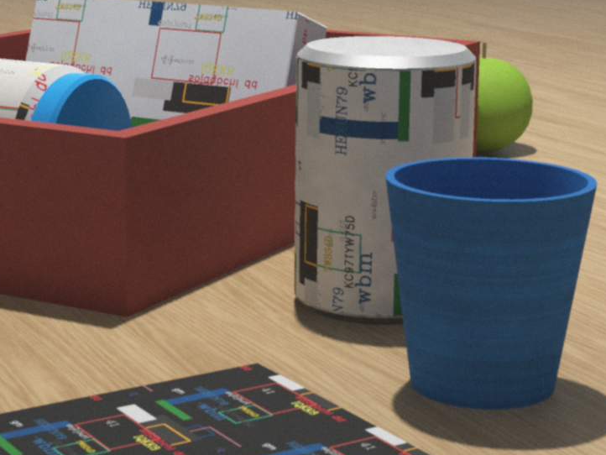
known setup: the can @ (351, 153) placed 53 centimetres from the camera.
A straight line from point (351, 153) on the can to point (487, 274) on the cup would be 9.7 centimetres long.
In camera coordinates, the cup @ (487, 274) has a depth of 44.8 centimetres.
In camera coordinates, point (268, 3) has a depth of 162.9 centimetres.
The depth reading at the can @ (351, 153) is 53 centimetres.
